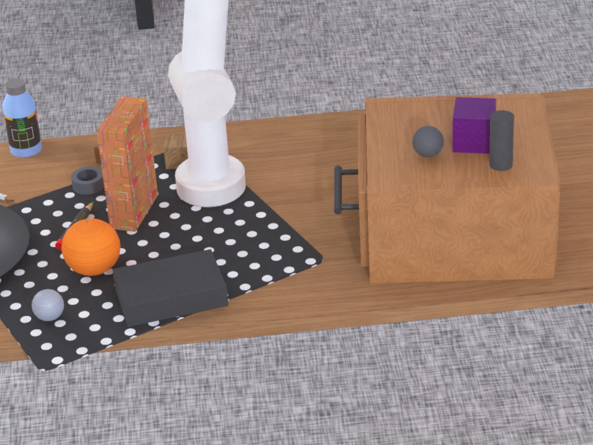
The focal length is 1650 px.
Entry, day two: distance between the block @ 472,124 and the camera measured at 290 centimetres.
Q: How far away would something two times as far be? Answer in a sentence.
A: That would be 580 centimetres.
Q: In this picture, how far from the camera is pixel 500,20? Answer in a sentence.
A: It's 578 centimetres away.
